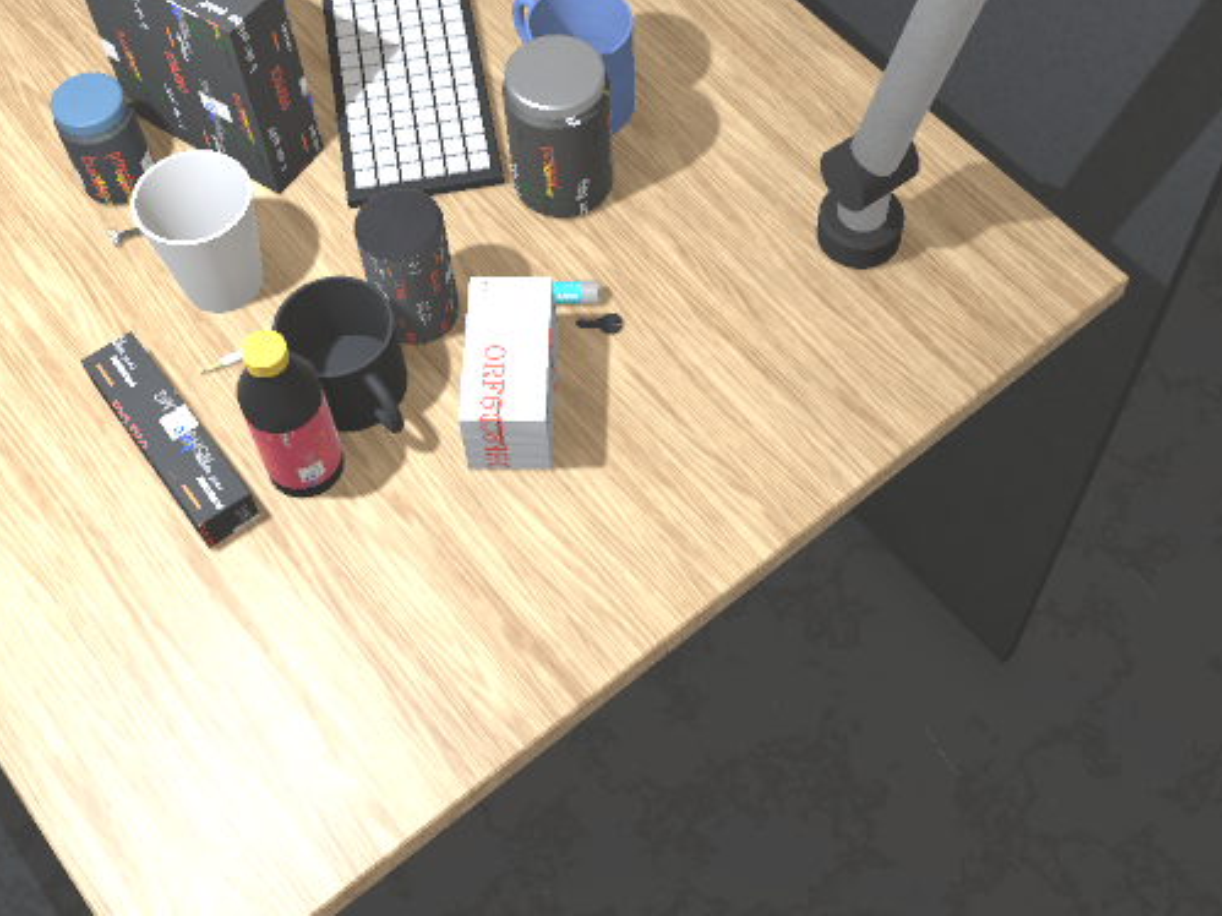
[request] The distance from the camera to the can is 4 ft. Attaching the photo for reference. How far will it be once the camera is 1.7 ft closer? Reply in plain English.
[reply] It works out to 2.3 ft.
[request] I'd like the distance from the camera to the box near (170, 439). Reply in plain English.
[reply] The camera is 4 ft from the box near (170, 439).
